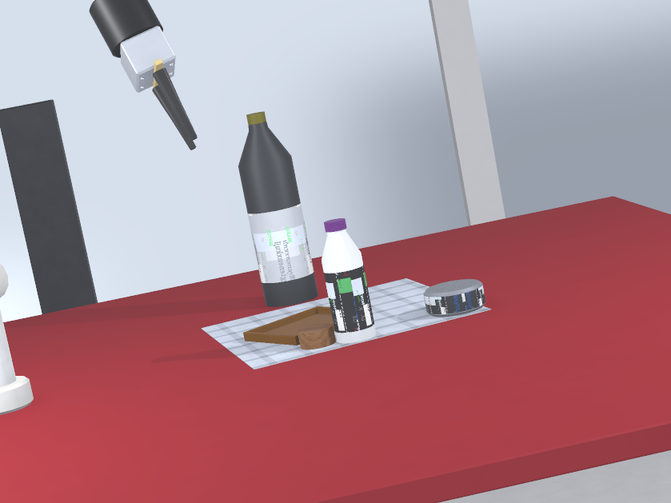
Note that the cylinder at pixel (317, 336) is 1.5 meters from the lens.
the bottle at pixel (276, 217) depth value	1.74 meters
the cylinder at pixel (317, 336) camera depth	1.5 meters
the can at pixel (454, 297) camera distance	1.53 meters
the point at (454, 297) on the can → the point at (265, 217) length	0.31 meters
